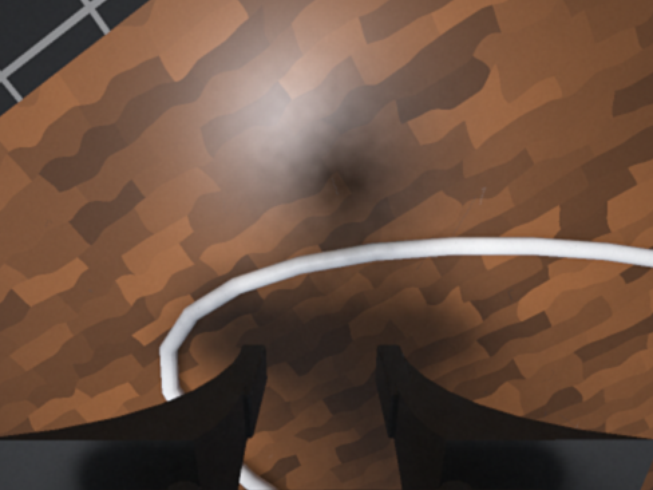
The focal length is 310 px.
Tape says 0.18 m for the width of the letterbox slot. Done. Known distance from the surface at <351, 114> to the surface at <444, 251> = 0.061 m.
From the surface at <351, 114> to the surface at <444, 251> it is 0.061 m.
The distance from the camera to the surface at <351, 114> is 0.111 m.
